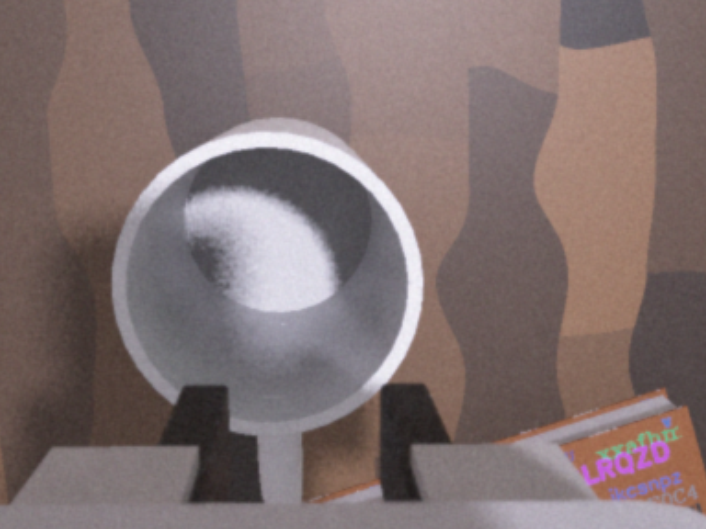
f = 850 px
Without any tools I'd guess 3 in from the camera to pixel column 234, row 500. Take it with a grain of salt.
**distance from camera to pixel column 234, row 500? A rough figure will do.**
12 in

